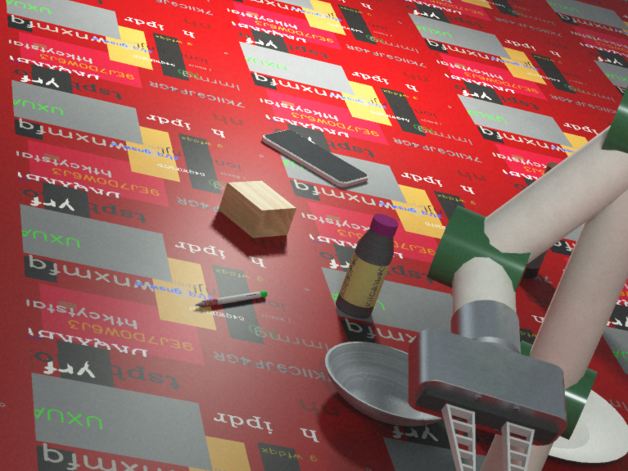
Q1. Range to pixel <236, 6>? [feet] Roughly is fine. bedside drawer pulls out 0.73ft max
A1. 10

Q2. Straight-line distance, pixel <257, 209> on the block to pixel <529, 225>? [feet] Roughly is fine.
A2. 2

